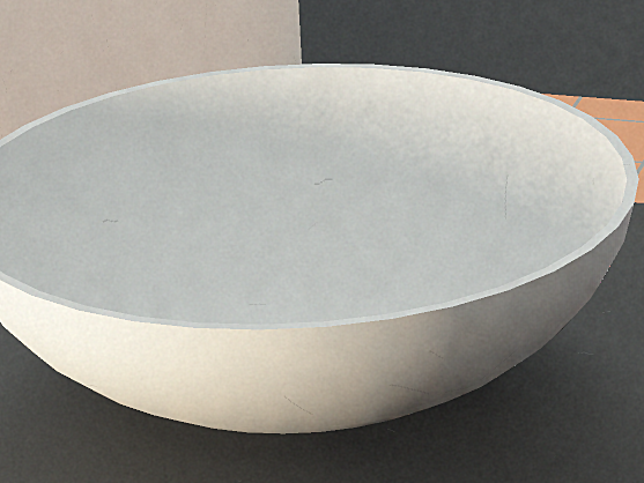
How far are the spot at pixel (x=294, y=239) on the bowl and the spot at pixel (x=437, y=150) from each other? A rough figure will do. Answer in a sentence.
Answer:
Going straight from the spot at pixel (x=294, y=239) on the bowl to the spot at pixel (x=437, y=150) covers 5 centimetres.
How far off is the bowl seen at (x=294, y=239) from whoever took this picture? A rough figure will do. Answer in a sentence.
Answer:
The depth at the bowl seen at (x=294, y=239) is 92 centimetres.
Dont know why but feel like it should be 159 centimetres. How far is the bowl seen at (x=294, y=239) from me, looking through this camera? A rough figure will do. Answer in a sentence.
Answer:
Relative to the camera, the bowl seen at (x=294, y=239) sits at a depth of 92 centimetres.
